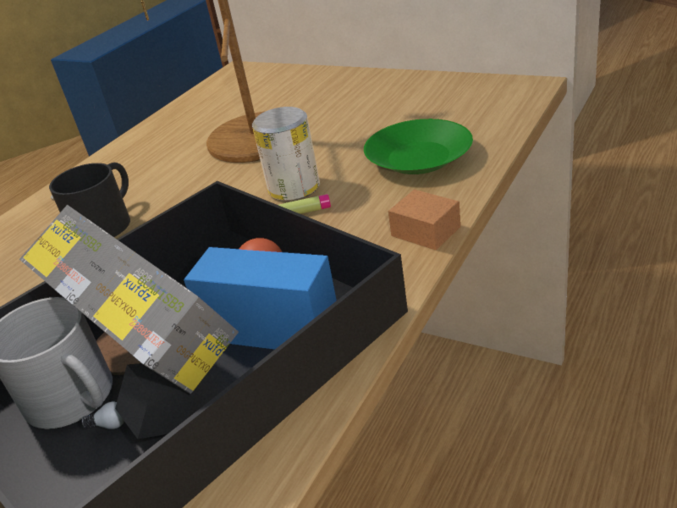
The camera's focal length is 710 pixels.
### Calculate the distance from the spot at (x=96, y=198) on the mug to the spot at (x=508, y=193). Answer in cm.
about 76.8 cm

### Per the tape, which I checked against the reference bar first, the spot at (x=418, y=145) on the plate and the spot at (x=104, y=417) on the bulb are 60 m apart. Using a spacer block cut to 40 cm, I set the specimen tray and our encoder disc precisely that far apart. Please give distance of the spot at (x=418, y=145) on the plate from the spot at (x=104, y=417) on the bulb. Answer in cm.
Roughly 59.7 cm. The 60 m figure must have the wrong number or unit.

